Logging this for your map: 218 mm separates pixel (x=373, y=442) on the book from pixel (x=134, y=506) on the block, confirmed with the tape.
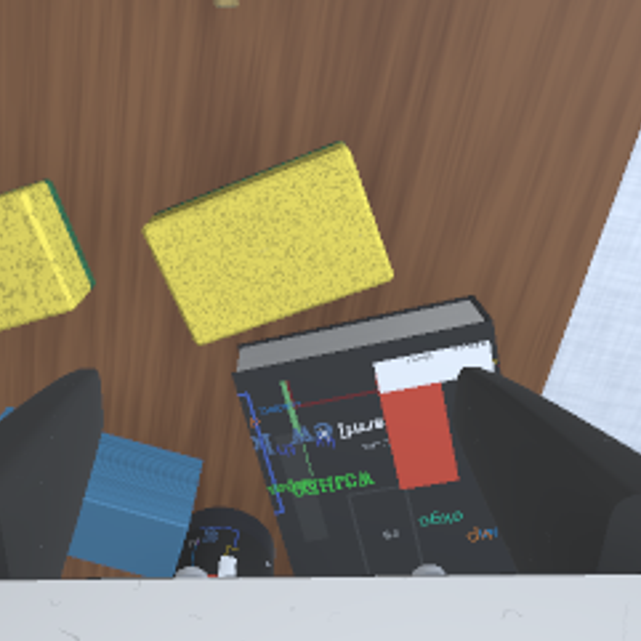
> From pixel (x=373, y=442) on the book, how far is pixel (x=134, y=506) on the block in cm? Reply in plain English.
Going straight from pixel (x=373, y=442) on the book to pixel (x=134, y=506) on the block covers 21.8 cm.
